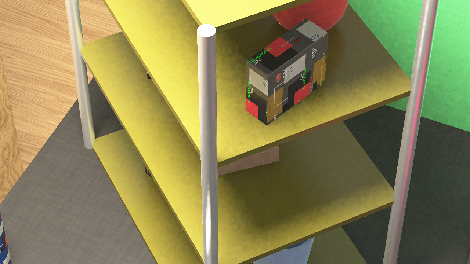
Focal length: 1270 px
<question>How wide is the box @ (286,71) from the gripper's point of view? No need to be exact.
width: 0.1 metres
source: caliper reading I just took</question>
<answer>0.1 metres</answer>
